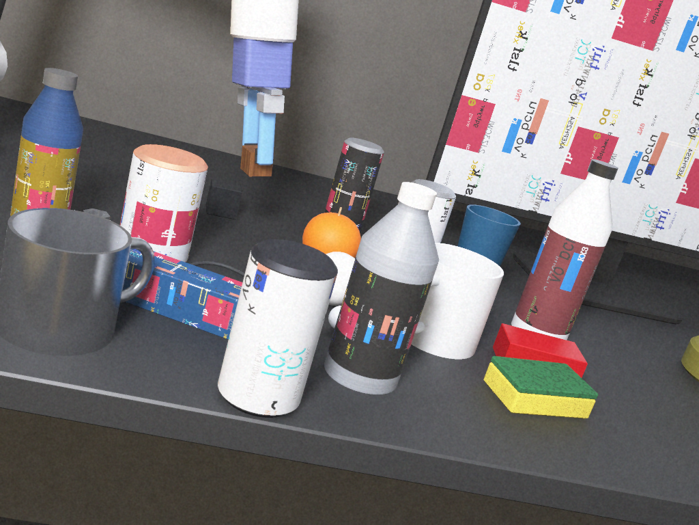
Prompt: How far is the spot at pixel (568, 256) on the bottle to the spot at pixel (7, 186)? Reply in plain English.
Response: A string stretched from the spot at pixel (568, 256) on the bottle to the spot at pixel (7, 186) would measure 25 in.

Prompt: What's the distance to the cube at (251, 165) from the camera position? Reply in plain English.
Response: Seen from the camera, the cube at (251, 165) lies at a depth of 34.6 in.

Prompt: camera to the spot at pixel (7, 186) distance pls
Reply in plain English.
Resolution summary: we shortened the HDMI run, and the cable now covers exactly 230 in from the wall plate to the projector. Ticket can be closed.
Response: Measured from the camera, the spot at pixel (7, 186) is 34.7 in away.

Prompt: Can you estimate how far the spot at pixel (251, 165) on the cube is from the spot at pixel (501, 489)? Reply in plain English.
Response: The segment joining the spot at pixel (251, 165) on the cube and the spot at pixel (501, 489) has a length of 17.9 in.

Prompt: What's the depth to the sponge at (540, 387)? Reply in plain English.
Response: The sponge at (540, 387) has a depth from the camera of 27.6 in.

